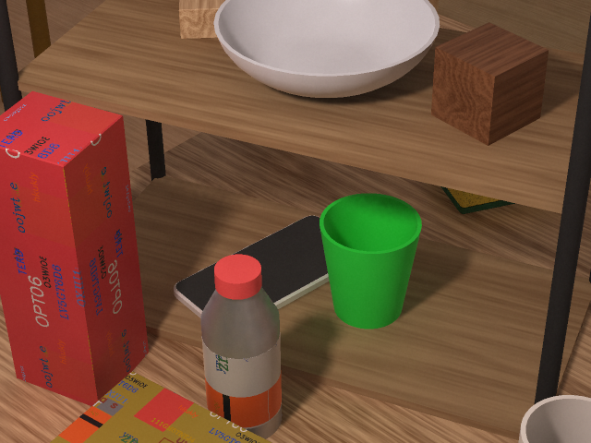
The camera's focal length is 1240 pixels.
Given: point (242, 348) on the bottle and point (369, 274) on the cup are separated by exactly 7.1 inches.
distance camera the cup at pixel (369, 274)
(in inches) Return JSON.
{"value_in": 46.6}
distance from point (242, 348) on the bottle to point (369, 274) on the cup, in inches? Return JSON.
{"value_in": 7.1}
